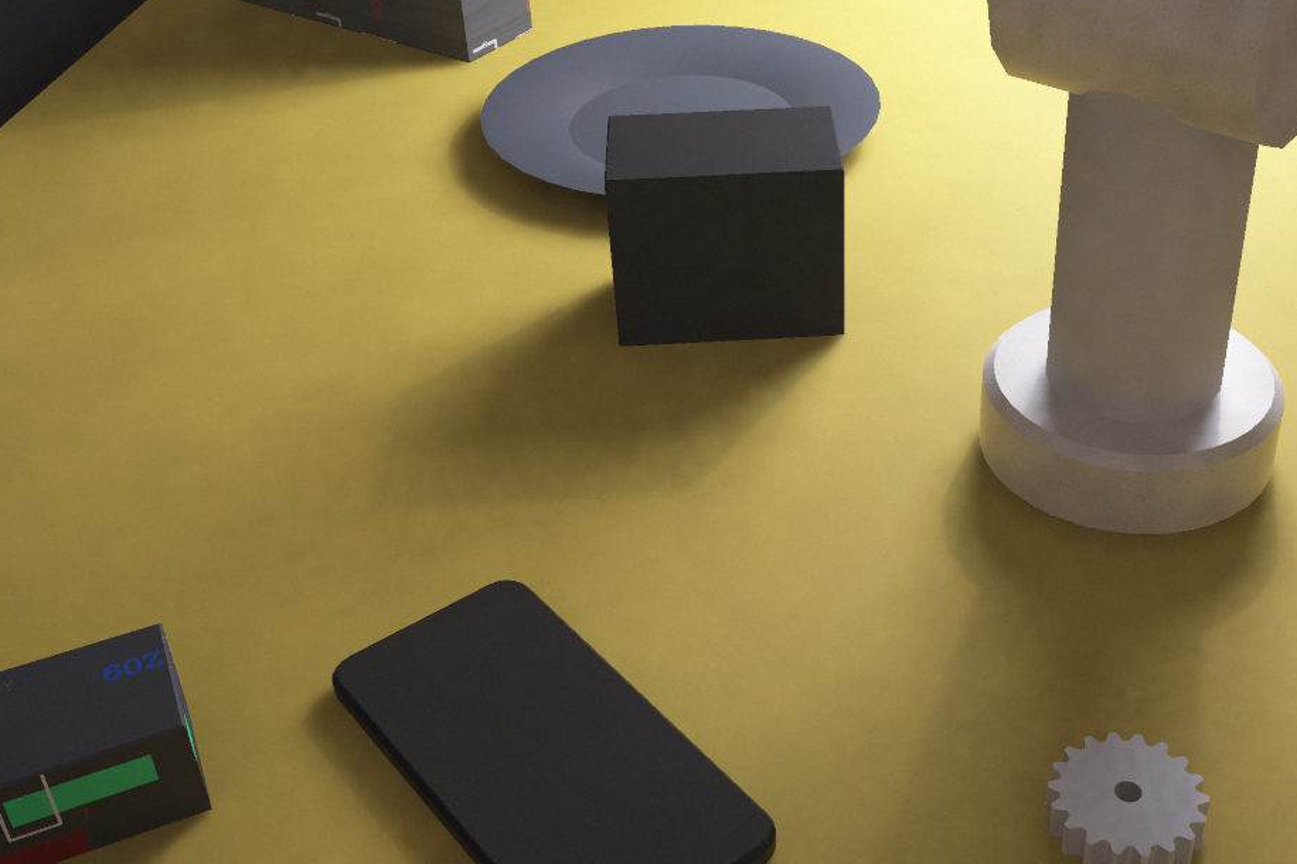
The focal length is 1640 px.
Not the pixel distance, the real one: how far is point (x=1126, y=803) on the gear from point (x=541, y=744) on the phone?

My estimate is 0.17m.

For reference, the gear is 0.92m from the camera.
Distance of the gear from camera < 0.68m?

No.

